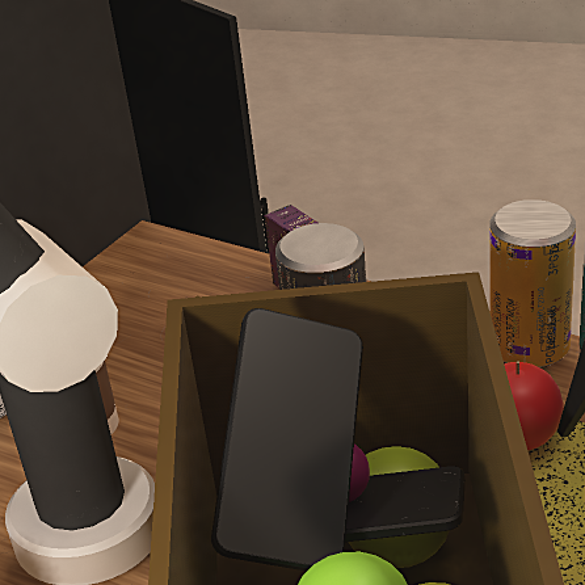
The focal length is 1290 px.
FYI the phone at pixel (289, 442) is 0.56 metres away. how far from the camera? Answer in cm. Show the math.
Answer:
Depth = 56.0 cm (as stated)
No estimate is needed, so the answer is 56.0 cm.
